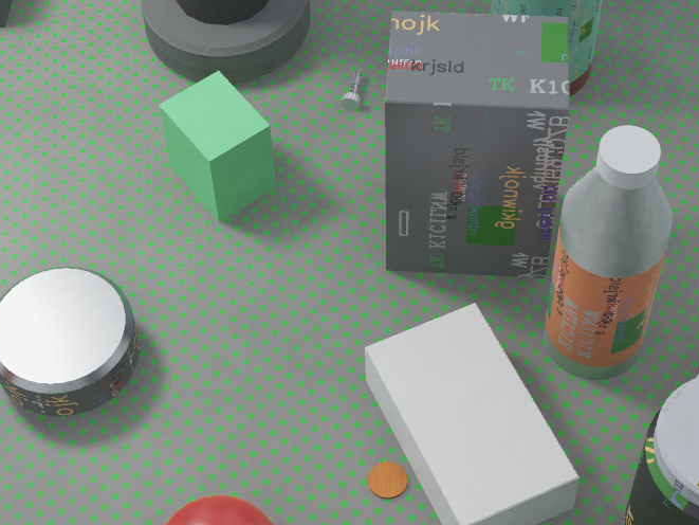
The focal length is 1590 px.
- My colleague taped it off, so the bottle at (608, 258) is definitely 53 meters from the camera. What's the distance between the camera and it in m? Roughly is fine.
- About 0.82 meters, going by the photo. Is 53 meters a typo?
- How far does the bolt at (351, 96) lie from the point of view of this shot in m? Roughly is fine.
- 1.02 meters.
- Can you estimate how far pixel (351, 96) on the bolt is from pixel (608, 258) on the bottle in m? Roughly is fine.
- 0.27 meters.
